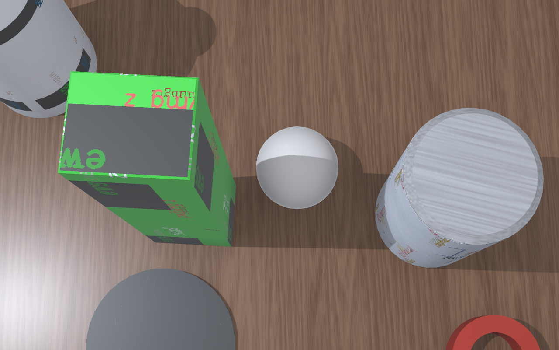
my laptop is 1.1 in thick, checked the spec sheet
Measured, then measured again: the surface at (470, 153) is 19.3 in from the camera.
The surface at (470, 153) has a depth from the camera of 19.3 in.
